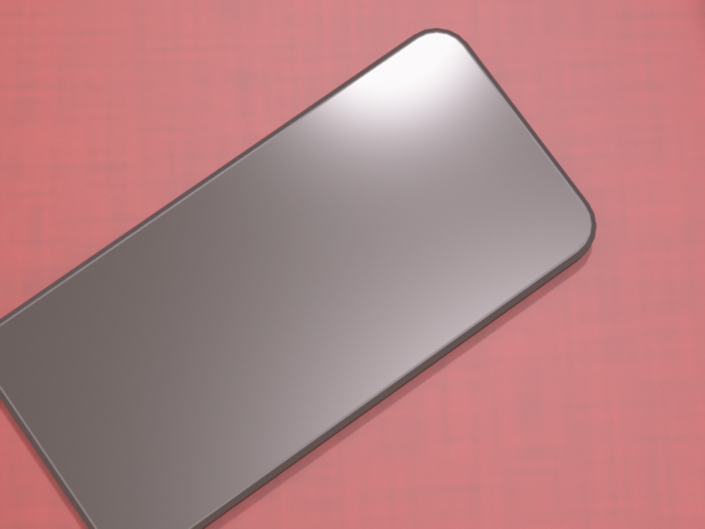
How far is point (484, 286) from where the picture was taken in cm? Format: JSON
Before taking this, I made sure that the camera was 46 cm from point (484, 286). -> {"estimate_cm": 46}
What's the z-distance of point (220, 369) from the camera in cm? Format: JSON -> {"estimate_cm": 45.5}
